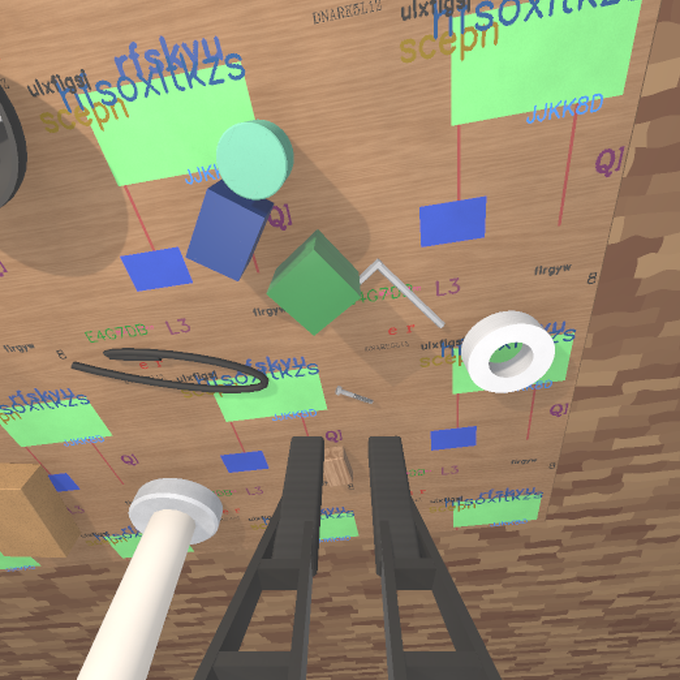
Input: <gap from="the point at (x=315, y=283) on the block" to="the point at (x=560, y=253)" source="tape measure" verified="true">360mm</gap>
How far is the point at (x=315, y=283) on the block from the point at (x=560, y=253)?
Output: 360mm.
